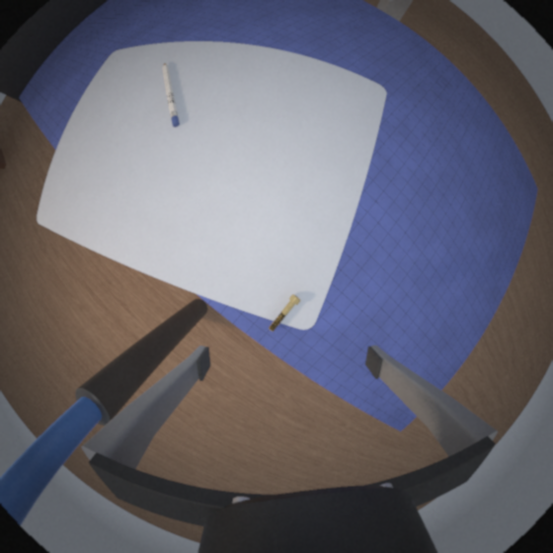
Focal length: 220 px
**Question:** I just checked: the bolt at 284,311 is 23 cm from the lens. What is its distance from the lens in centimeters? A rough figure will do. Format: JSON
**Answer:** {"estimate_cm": 23}

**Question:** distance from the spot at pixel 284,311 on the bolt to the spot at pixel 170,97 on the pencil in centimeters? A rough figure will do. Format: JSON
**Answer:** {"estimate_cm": 30}

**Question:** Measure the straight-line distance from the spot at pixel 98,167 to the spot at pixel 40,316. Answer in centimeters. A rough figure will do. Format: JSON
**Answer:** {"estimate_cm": 162}

